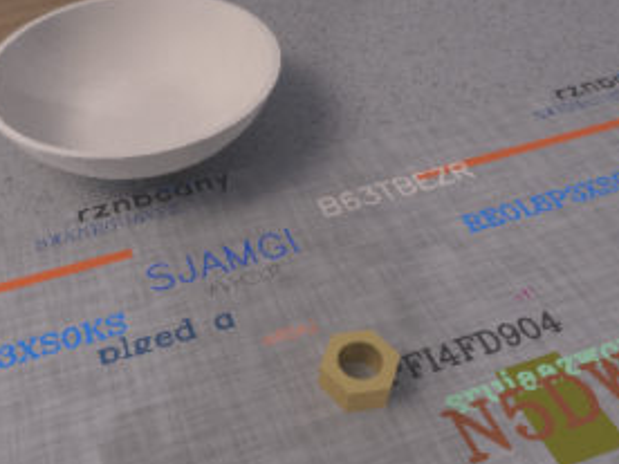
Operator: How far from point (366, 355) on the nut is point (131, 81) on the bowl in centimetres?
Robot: about 16.5 cm
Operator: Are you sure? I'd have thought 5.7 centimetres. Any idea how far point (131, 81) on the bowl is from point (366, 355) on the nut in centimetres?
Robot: about 16.5 cm
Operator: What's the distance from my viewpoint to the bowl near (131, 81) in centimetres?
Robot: about 28.1 cm
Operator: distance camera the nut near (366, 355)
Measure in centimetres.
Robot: about 18.8 cm
